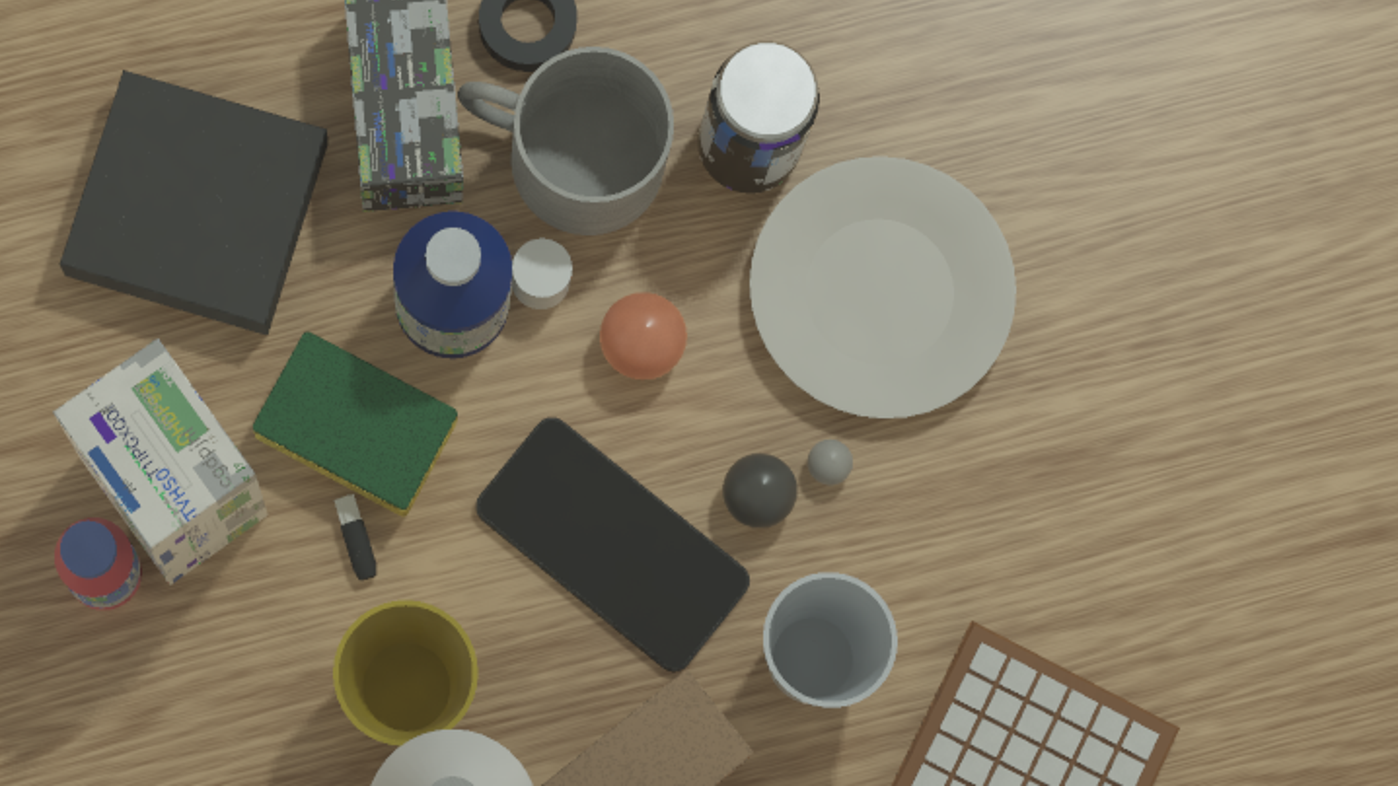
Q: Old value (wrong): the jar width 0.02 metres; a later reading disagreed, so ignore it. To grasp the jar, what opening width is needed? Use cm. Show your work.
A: Depth ≈ 217.0 cm
Edges: (707, 100), (808, 133)
Apparent size = √((808 − 707)² + (133 − 100)²) = 106 px
Focal length ≈ 3920 px
Physical size = depth × apparent size / focal length = 217.0 × 106 / 3920 = 5.9 cm
